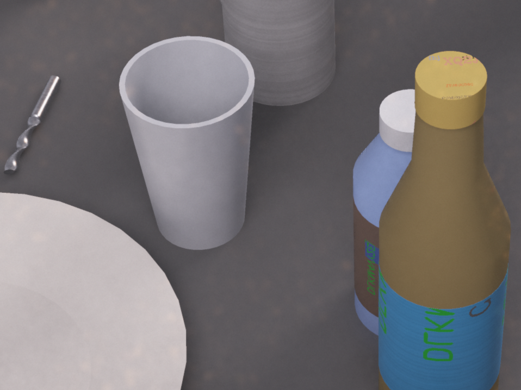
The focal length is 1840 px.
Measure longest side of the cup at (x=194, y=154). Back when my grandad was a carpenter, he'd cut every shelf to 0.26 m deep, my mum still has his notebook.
Approximately 0.117 m
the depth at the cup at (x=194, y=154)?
Approximately 0.949 m
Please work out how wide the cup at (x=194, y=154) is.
Approximately 0.061 m
